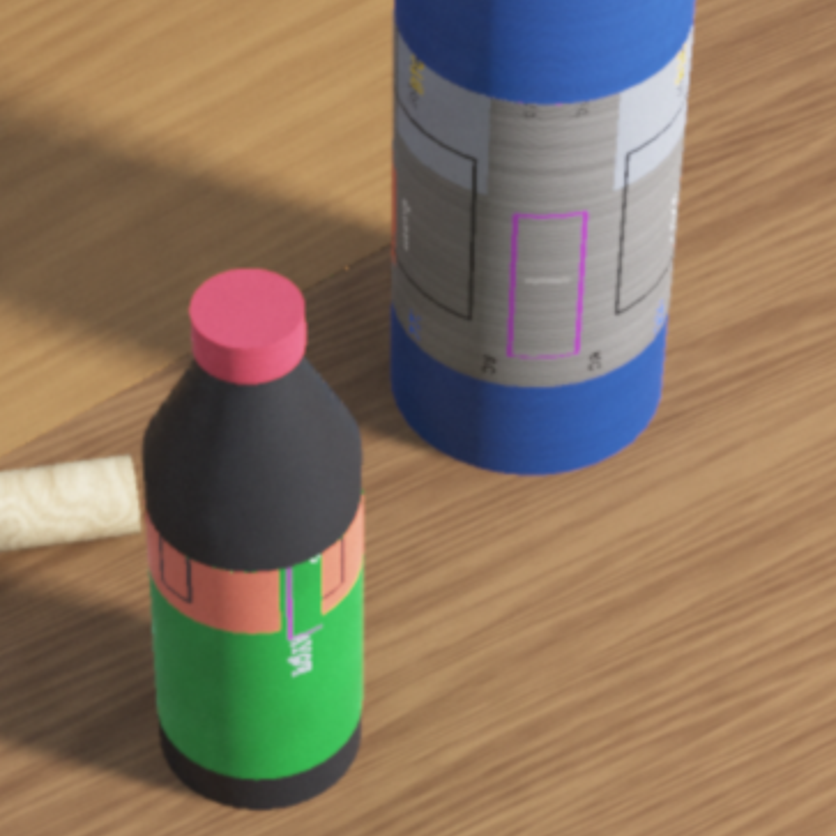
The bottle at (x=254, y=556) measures 58 mm across.
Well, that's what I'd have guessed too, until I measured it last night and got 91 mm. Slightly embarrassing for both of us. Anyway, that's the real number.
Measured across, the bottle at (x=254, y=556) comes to 91 mm.
